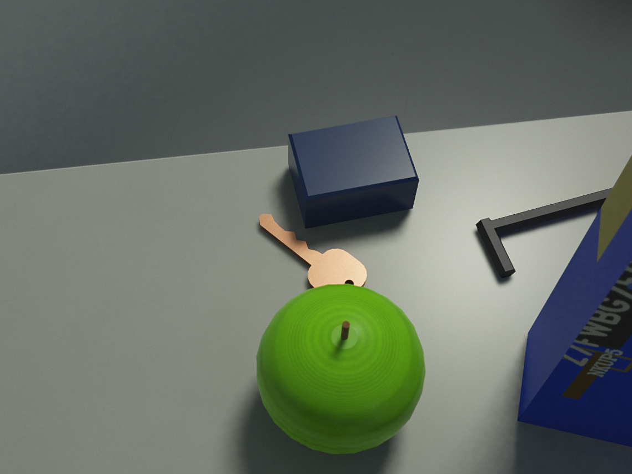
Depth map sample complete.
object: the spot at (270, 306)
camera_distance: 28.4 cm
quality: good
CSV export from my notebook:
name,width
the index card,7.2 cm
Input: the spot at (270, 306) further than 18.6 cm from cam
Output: yes
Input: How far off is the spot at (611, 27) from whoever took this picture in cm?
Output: 108.2 cm.
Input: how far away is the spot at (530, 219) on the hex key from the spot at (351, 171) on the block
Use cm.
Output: It comes to 6.4 cm.
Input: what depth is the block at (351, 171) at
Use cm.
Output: That's 28.7 cm.
